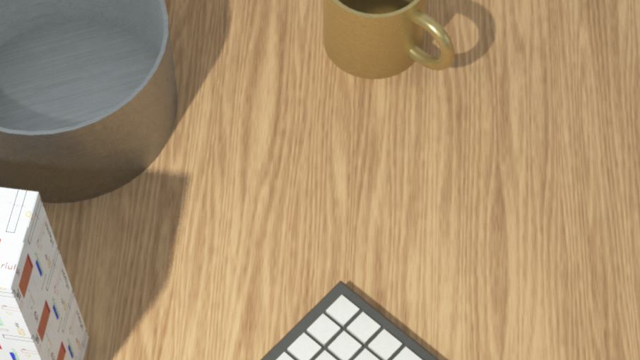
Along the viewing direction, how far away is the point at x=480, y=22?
The depth is 111.6cm.
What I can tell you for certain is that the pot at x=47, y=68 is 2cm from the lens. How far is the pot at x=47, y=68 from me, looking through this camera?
Roughly 109.3cm. The 2cm figure must have the wrong number or unit.
